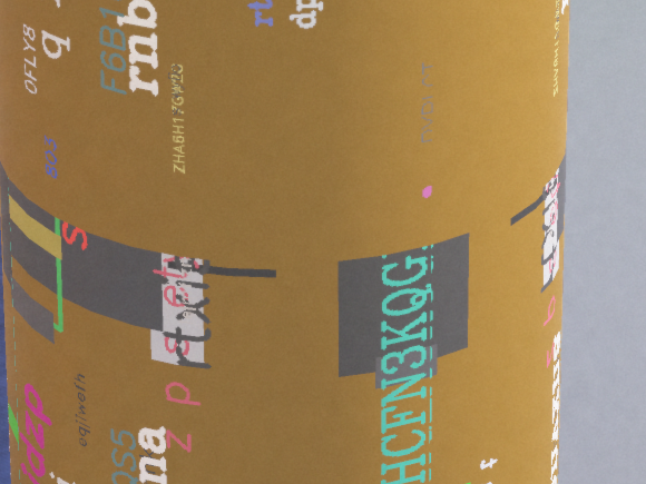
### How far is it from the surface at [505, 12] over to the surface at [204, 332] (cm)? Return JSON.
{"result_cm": 4.9}

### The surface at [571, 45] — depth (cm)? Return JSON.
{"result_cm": 70.6}

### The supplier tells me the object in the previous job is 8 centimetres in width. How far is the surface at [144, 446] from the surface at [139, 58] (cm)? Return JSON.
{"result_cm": 4.8}

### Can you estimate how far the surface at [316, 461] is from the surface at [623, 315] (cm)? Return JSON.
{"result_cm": 14.6}

